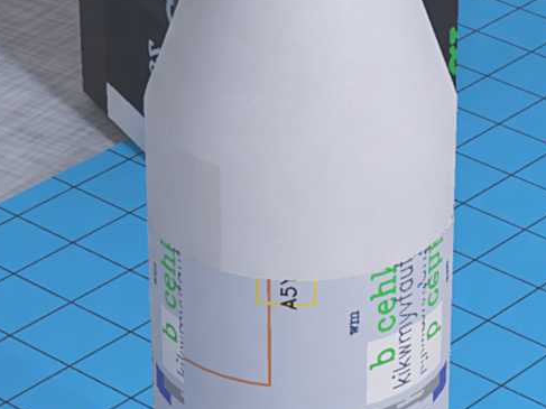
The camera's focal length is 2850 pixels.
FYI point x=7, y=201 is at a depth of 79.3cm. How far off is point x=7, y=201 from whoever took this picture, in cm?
79.3
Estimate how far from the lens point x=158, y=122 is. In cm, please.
53.6
